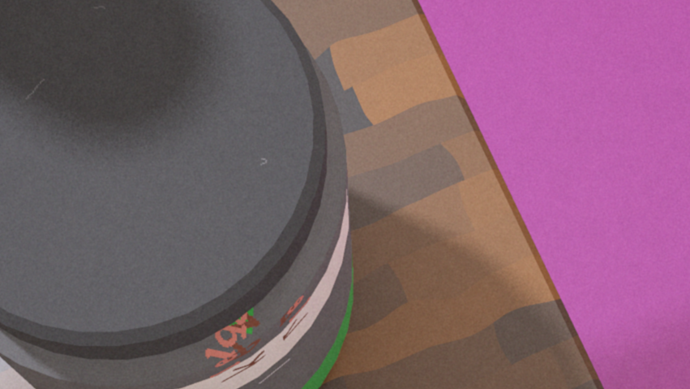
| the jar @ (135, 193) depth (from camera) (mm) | 267 |
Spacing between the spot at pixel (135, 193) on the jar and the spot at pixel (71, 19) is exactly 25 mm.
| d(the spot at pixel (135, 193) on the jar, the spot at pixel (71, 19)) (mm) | 25 |
